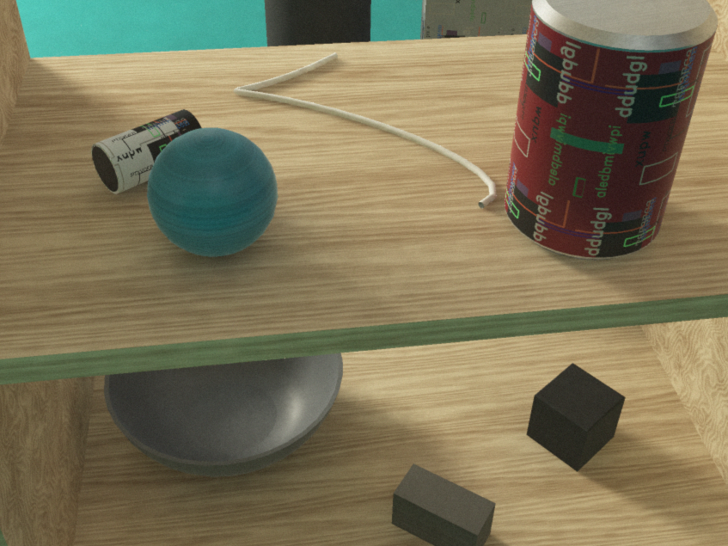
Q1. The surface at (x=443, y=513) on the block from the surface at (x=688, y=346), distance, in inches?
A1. About 9 in

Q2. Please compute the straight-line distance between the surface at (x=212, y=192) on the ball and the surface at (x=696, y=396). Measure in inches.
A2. About 16.5 in

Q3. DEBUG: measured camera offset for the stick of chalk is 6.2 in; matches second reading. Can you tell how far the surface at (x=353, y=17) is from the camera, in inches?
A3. About 27.7 in

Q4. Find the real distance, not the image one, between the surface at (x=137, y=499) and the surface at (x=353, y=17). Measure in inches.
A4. About 15.6 in

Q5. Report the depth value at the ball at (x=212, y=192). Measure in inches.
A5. About 14.2 in

